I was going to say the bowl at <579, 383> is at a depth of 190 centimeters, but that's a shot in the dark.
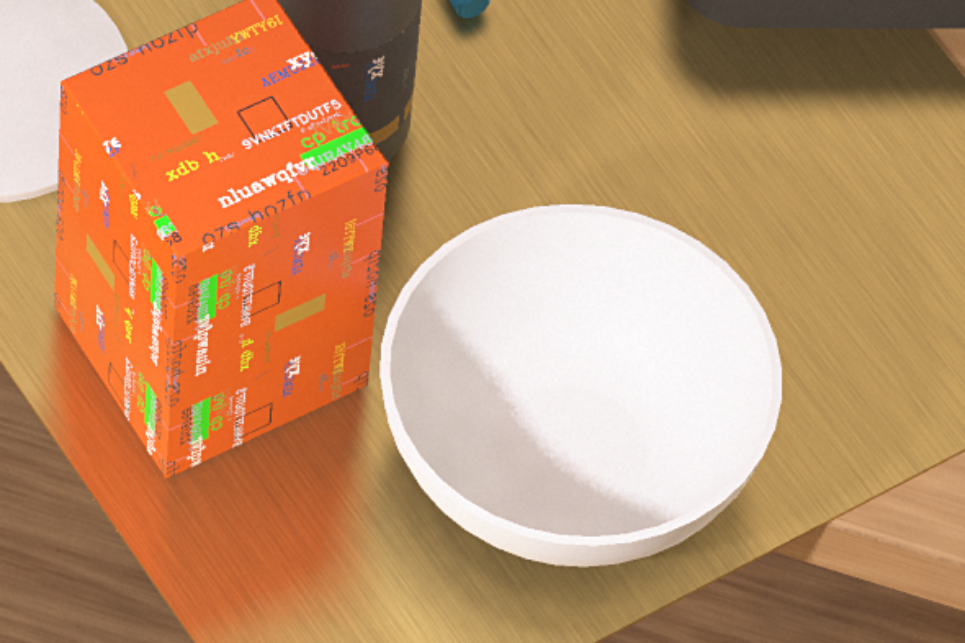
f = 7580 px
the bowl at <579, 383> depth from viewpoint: 236 centimeters.
